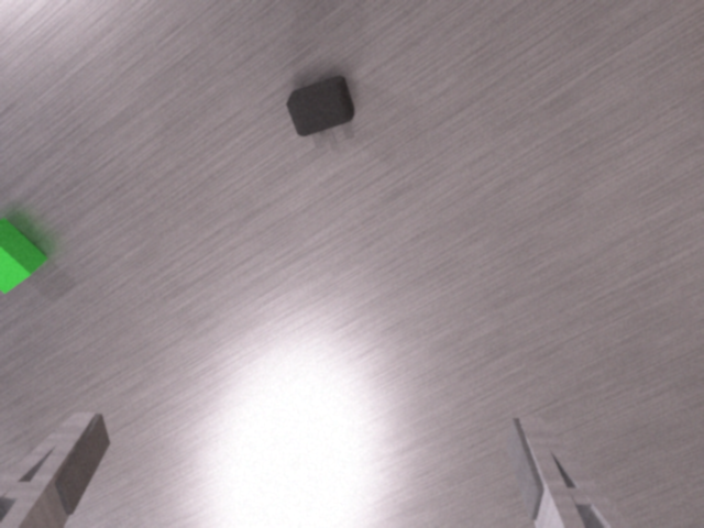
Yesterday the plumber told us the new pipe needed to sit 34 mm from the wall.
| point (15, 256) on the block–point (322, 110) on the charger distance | 259 mm. |
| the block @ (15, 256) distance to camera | 407 mm. |
